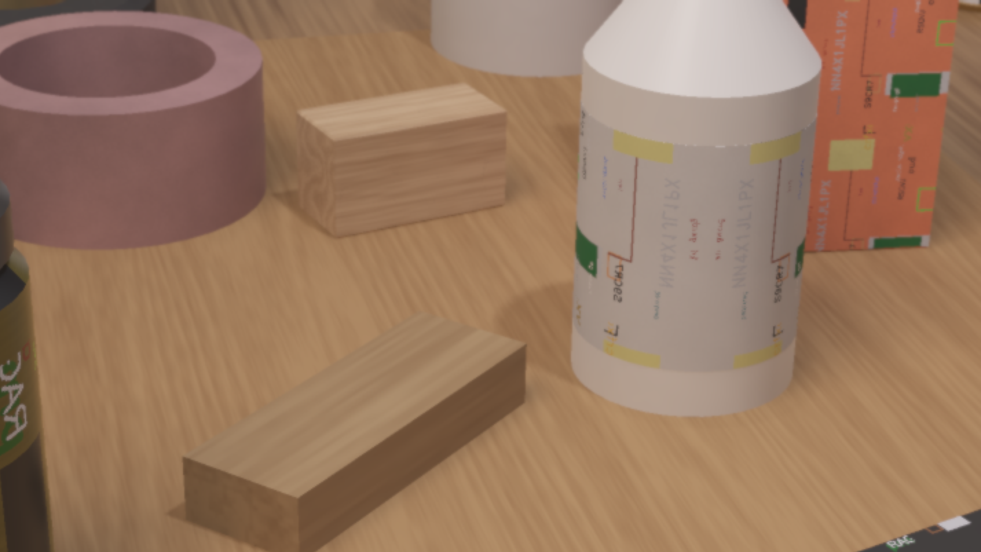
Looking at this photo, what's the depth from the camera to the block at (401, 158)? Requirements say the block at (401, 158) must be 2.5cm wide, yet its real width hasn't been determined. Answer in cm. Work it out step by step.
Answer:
Physical size ≈ 4.5 cm
Edge pixels: (392, 96), (413, 222)
Size in the image = sqrt((413 - 392)^2 + (222 - 96)^2) = 128 px
Focal length ≈ 2210 px
Depth = focal length * physical size / size in the image = 2210 * 4.5 / 128 = 77.7 cm
